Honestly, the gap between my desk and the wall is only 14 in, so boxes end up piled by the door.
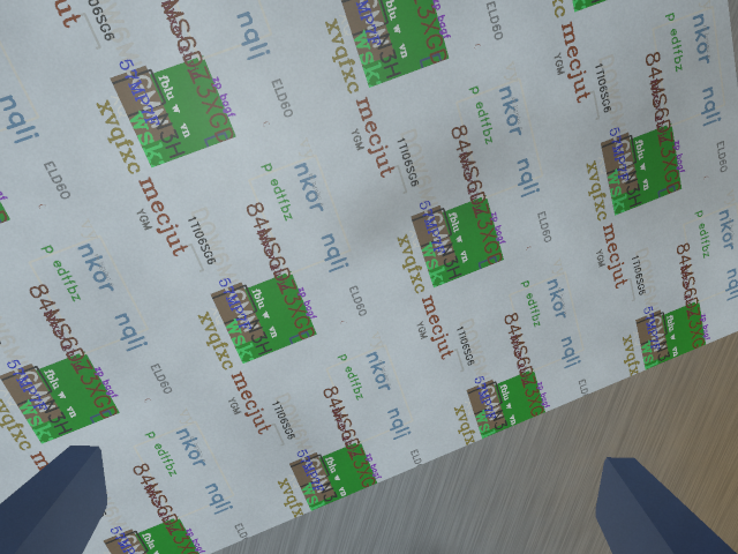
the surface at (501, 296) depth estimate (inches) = 8.7
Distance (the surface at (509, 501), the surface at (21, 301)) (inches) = 7.6
